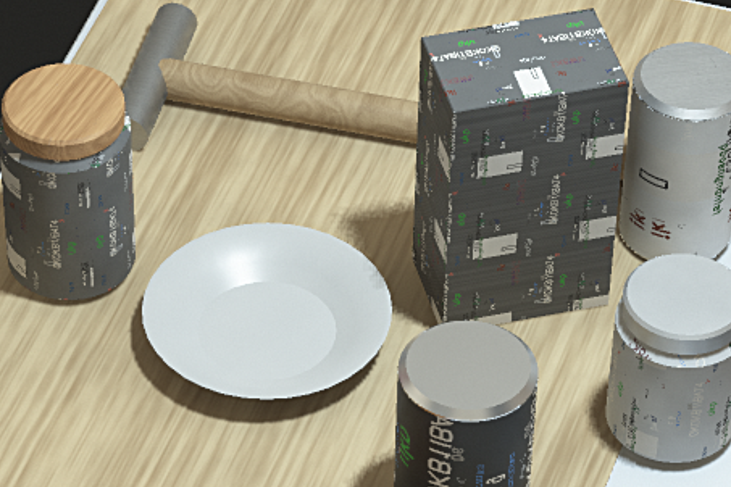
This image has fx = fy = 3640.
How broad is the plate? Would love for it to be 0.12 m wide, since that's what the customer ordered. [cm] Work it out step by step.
Depth ≈ 208.3 cm
Edge pixels: (142, 311), (391, 311)
Size in the image = 391 − 142 = 249 px
Actual size = depth × size in the image ÷ focal length = 208.3 × 249 ÷ 3640 = 14.2 cm
